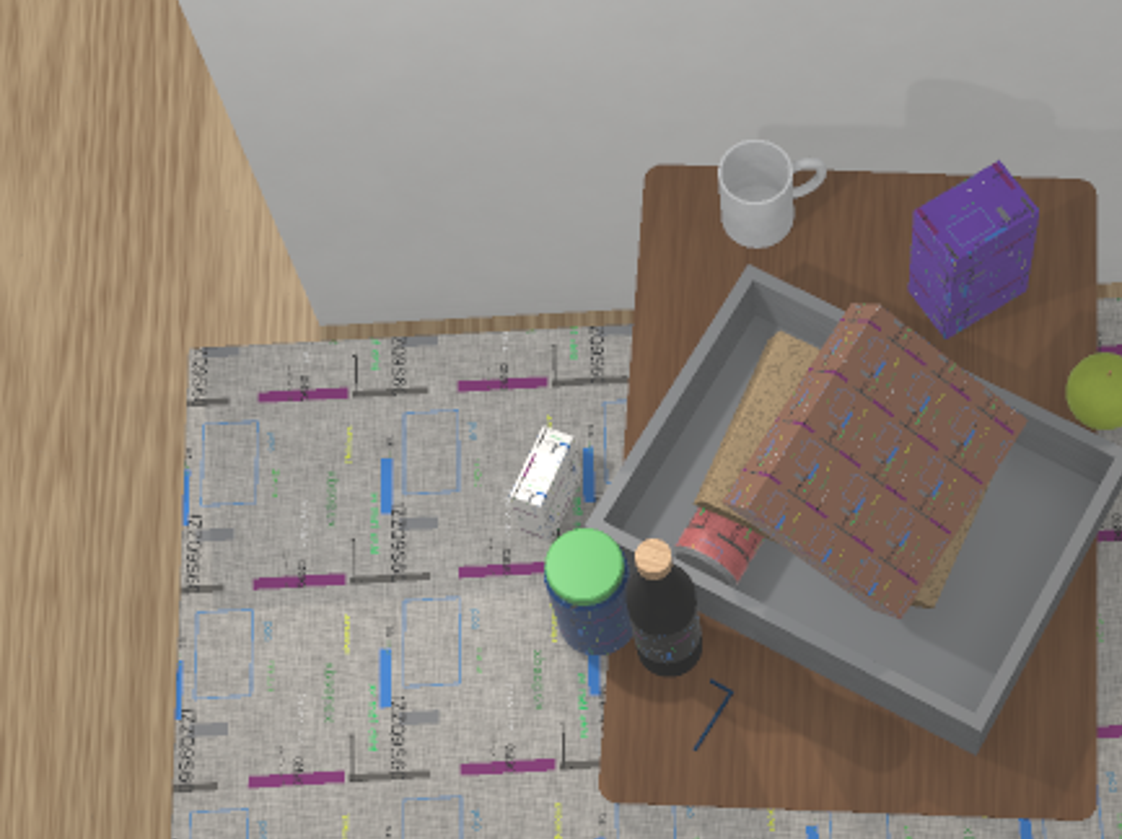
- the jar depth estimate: 2.09 m
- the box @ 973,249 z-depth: 2.19 m
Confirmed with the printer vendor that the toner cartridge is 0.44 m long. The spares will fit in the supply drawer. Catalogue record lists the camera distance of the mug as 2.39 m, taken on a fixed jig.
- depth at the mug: 2.39 m
